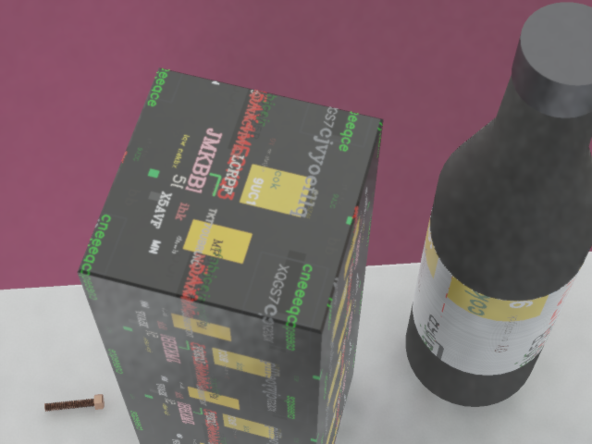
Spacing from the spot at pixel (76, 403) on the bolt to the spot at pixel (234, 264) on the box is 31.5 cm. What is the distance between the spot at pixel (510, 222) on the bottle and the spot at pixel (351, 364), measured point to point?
18.1 cm.
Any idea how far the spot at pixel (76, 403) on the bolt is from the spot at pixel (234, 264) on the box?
31.5 cm.
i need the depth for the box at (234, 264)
47.1 cm.
